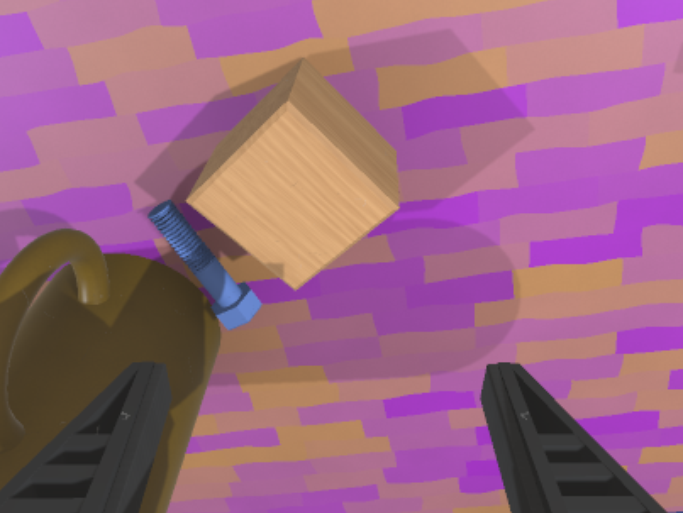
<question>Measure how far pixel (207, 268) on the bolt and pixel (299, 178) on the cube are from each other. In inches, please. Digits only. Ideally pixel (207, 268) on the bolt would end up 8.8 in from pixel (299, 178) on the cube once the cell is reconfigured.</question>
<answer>2.7</answer>
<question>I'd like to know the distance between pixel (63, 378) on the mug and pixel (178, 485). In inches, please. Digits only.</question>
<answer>5.9</answer>
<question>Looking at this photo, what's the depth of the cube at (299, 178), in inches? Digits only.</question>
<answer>6.3</answer>
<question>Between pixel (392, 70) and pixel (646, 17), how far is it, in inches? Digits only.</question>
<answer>2.9</answer>
